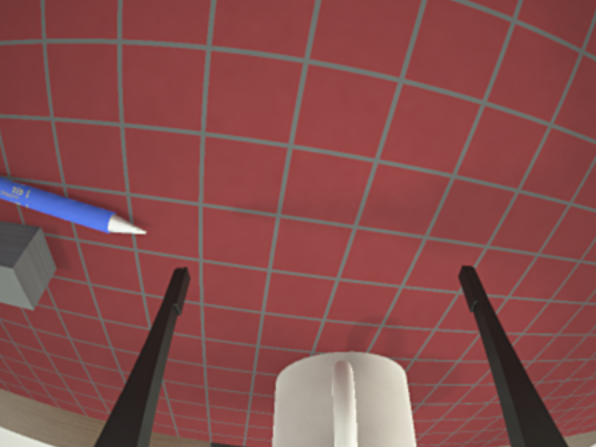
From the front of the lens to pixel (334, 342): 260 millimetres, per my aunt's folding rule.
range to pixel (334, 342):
260 millimetres
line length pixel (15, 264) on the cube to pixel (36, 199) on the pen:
39 millimetres
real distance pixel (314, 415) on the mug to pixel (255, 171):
161 millimetres
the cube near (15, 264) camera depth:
178 millimetres
